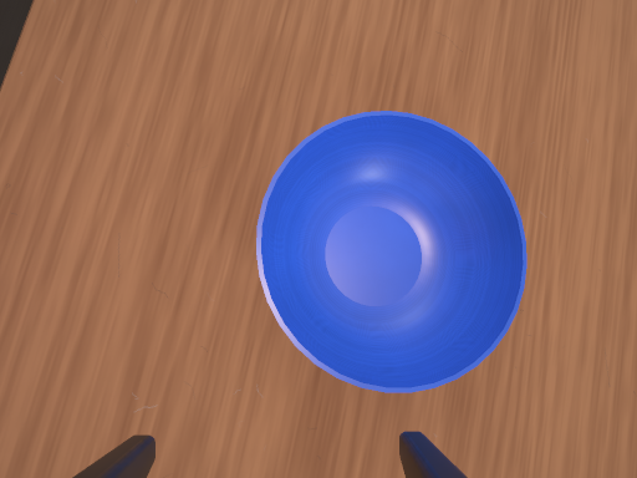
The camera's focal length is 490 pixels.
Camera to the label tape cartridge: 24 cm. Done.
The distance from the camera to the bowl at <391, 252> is 37 cm.
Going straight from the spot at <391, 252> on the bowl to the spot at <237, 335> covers 13 cm.
